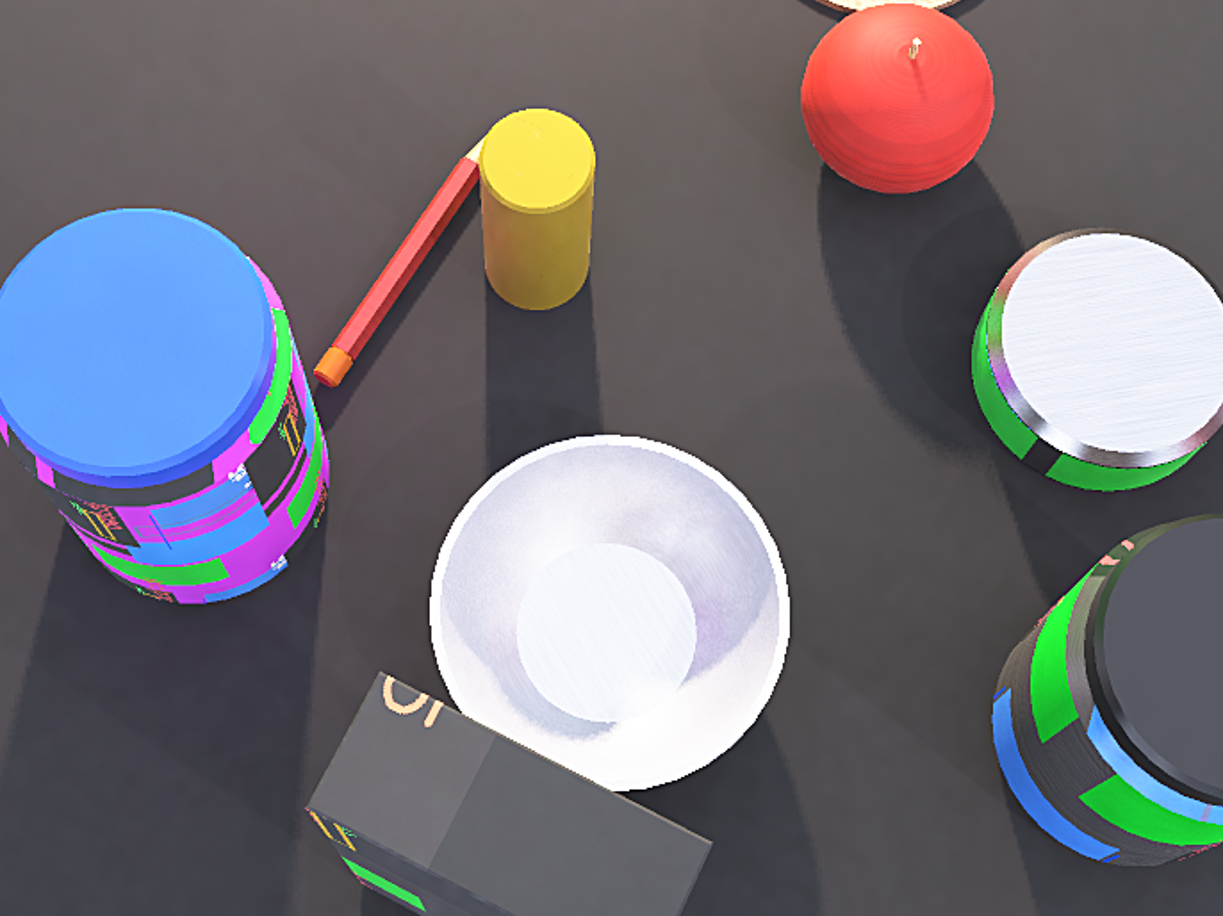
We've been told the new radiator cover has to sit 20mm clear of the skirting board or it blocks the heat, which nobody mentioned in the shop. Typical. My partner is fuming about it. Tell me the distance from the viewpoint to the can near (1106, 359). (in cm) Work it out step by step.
True size ≈ 8.8 cm
Opposite edges: (1011, 451), (1197, 266)
Size in the image = √((1197 − 1011)² + (451 − 266)²) = 262 px
Focal length ≈ 2040 px
Depth = focal length × true size / size in the image = 2040 × 8.8 / 262 = 68.5 cm
